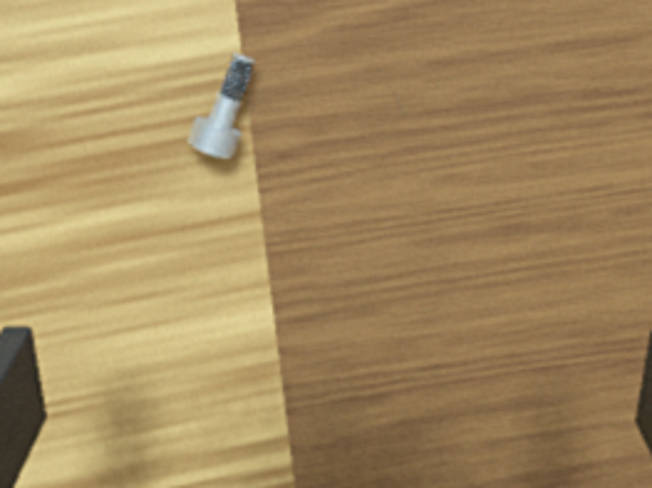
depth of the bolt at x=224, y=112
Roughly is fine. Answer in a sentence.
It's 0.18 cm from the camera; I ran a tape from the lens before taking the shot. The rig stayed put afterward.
0.18 cm can't be right. It looks like about 0.18 m.
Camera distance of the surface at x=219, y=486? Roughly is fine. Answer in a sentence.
The surface at x=219, y=486 sits about 0.22 m away.
